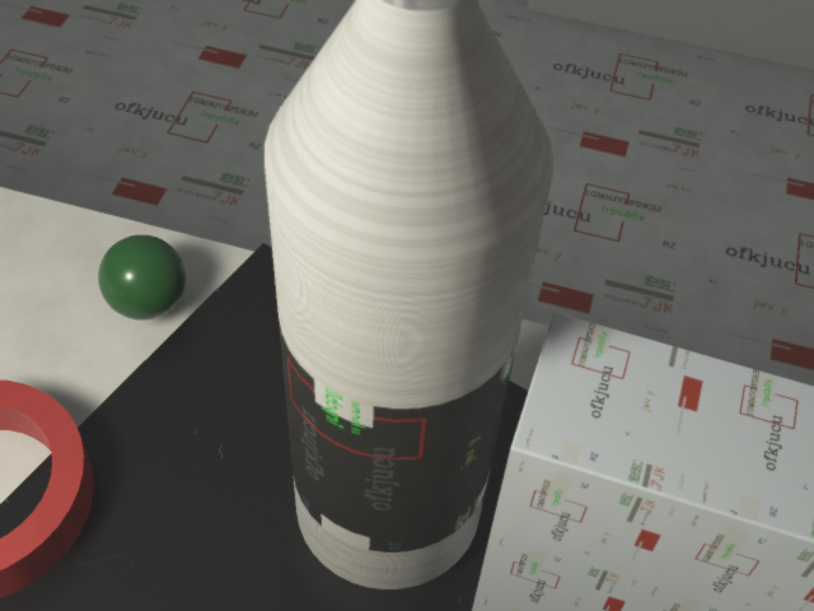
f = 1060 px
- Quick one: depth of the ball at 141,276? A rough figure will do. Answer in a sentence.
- The ball at 141,276 sits about 0.54 m away.
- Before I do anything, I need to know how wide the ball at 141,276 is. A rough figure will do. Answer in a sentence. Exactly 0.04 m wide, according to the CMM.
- You said it's 0.04 m.
